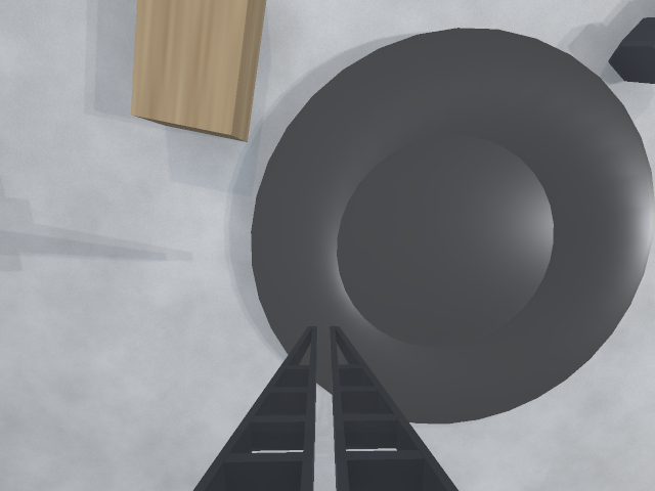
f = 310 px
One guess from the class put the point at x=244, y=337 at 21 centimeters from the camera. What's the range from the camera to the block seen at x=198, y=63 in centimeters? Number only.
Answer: 13.2
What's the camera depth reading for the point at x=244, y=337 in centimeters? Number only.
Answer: 19.3
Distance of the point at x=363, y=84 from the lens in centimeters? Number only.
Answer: 15.1
